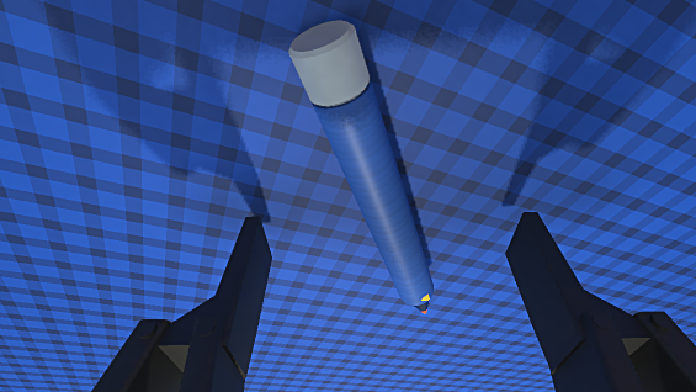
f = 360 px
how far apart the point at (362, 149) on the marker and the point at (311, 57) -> Around 2.8 cm
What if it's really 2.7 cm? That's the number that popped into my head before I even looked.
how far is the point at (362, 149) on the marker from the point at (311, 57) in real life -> Around 2.8 cm
